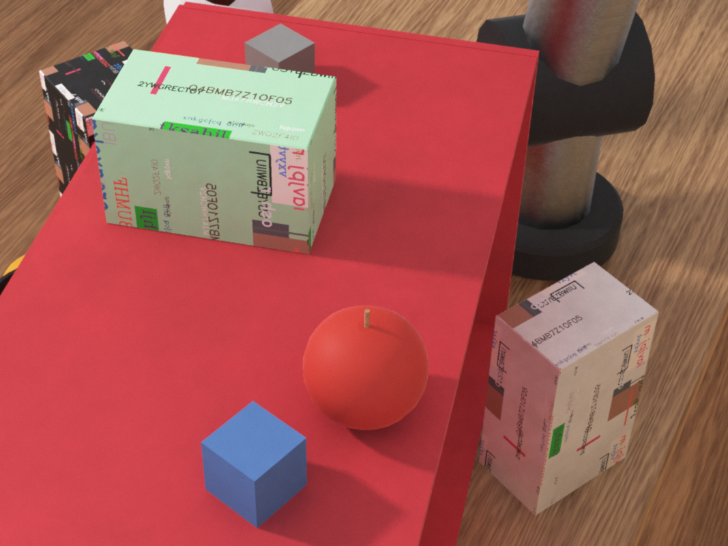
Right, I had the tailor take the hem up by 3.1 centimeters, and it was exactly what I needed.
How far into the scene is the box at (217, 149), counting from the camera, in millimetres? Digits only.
745
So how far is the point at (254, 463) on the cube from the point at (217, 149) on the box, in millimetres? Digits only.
195
